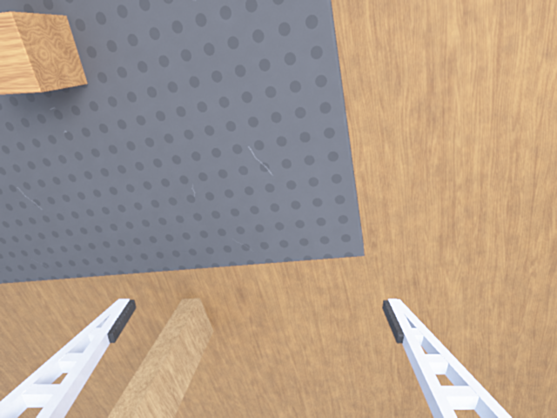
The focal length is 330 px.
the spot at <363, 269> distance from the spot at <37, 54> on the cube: 1.35 m
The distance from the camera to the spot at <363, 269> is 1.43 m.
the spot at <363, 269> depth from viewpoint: 1.43 m
